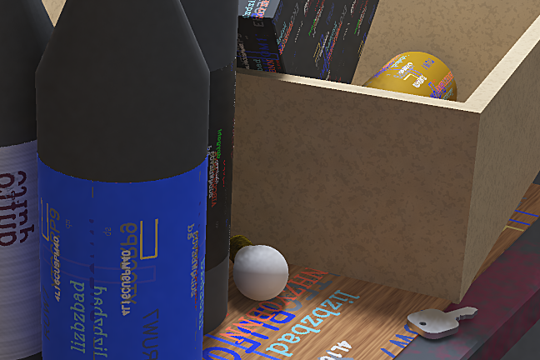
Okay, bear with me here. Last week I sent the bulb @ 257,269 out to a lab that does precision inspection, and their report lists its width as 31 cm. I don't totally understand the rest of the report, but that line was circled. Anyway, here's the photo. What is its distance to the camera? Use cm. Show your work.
31 cm can't be right, so I'll go by the picture.
Physical span ~ 3.1 cm
Edges: (233, 267), (287, 267)
Span in the image = 287 - 233 = 54 px
Focal length ~ 1280 px
Depth = focal length * physical span / span in the image = 1280 * 3.1 / 54 = 73.5 cm
